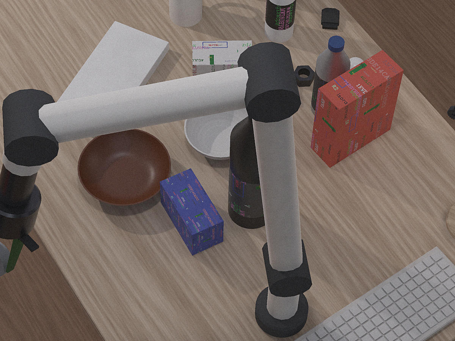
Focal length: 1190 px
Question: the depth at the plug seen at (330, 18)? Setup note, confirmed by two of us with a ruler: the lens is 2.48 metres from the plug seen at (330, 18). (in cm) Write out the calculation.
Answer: Depth = 248.0 cm, as given
No estimate is needed, so the answer is 248.0 cm.
